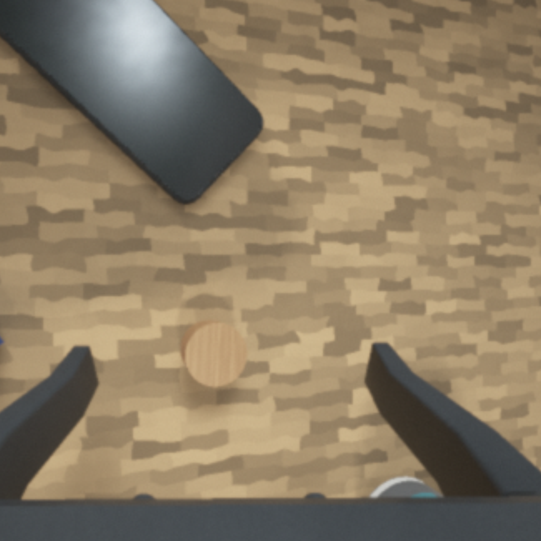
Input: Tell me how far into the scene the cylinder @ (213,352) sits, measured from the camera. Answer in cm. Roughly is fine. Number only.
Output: 18
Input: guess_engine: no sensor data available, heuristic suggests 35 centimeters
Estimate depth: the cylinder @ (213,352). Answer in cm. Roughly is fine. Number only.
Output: 18
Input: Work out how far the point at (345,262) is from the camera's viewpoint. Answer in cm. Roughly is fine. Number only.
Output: 24
